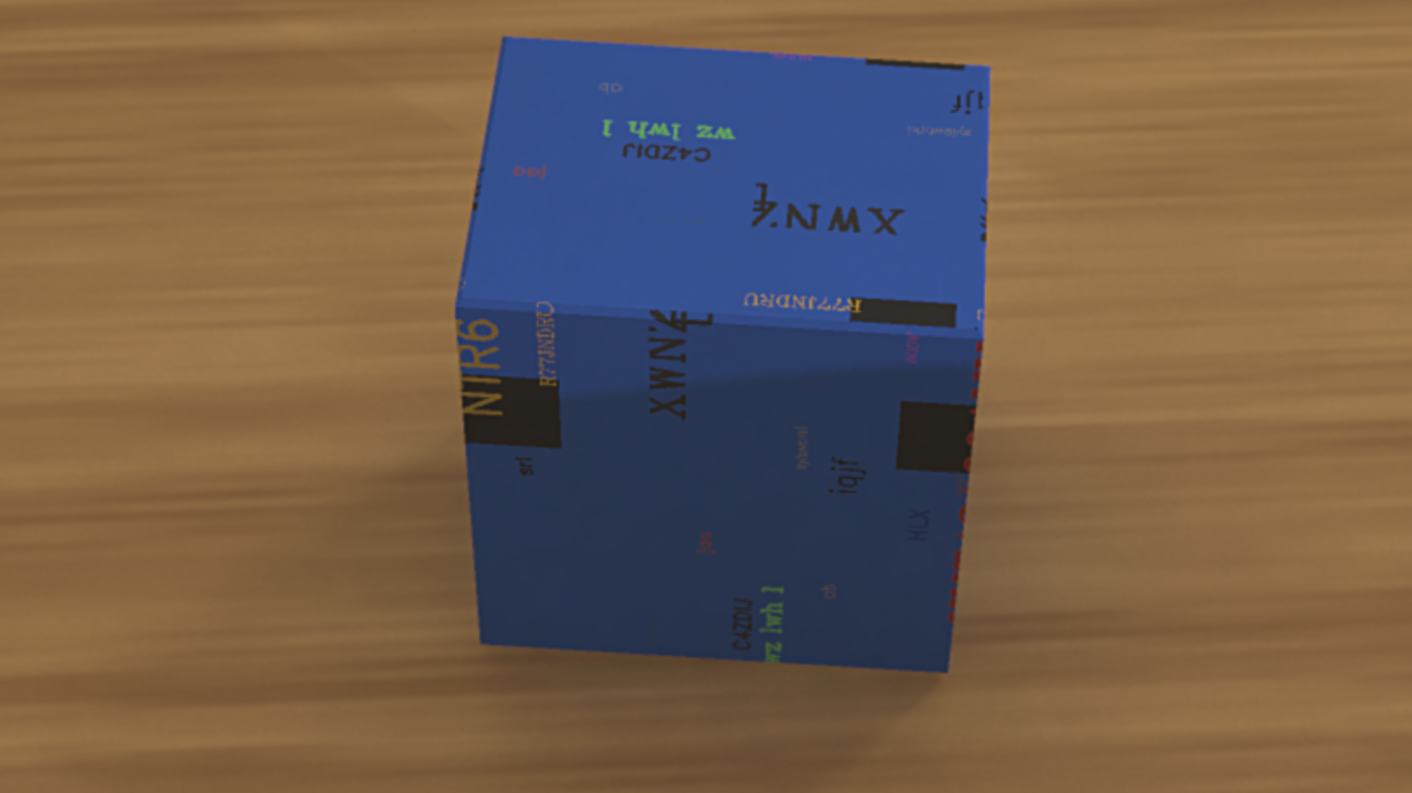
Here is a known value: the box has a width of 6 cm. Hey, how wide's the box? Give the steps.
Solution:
Actual span = 6.0 cm, as given
Answer: 6.0 cm
